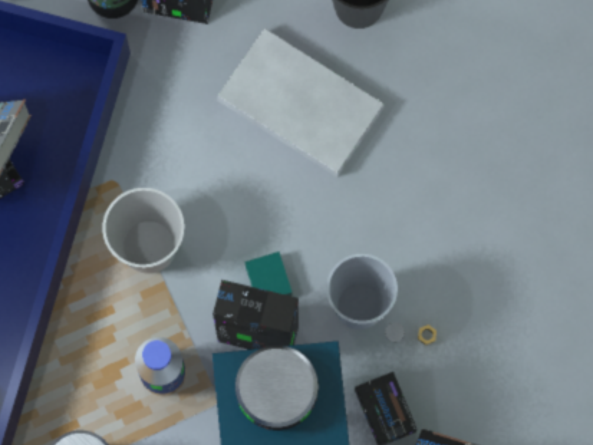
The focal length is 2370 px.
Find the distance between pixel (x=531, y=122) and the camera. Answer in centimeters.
267 cm
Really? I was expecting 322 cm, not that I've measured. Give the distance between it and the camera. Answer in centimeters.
267 cm
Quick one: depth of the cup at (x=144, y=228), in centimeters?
264 cm
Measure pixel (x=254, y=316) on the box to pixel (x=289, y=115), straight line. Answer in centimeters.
30 cm
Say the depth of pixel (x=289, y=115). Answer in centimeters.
265 cm
